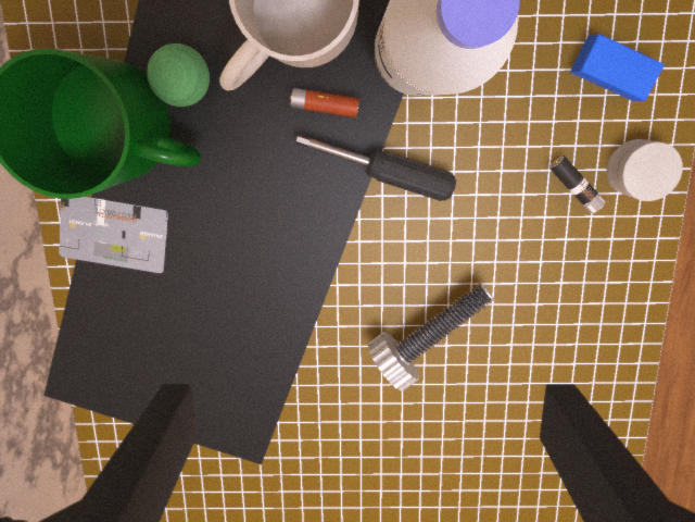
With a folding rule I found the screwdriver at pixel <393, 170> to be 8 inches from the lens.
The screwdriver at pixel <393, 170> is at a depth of 8 inches.
